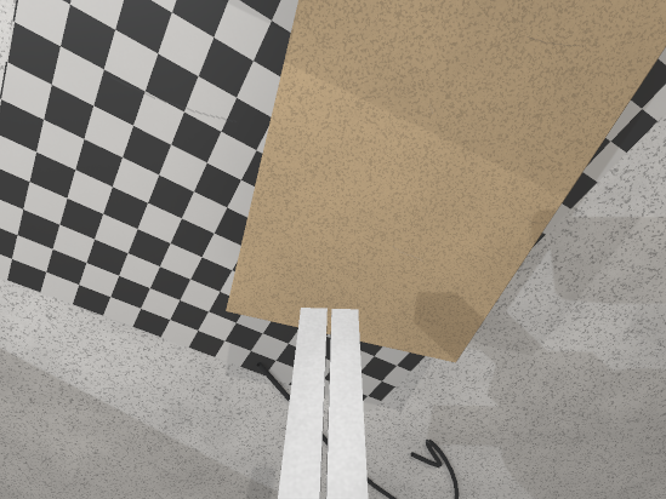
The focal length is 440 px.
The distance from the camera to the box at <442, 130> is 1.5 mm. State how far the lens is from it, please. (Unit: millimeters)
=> It looks closer to 139 mm, so I'd double-check that 1.5 mm.
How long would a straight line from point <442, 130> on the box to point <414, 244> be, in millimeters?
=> 43 mm
